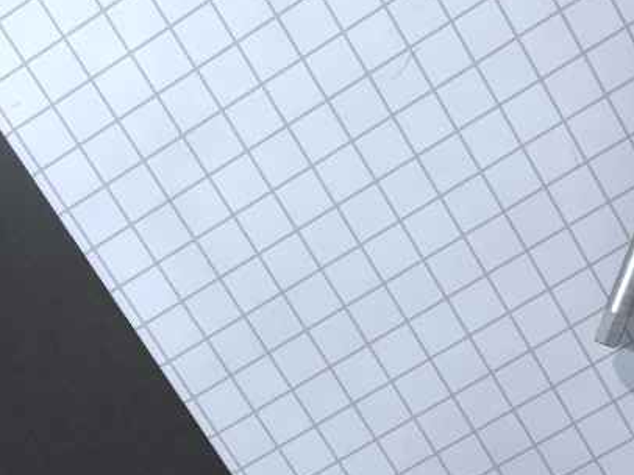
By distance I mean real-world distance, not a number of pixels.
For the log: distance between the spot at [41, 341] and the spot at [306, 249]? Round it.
73 cm
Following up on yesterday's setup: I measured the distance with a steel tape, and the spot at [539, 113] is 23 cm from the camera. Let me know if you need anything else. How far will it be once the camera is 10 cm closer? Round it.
13 cm
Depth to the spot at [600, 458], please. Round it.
24 cm
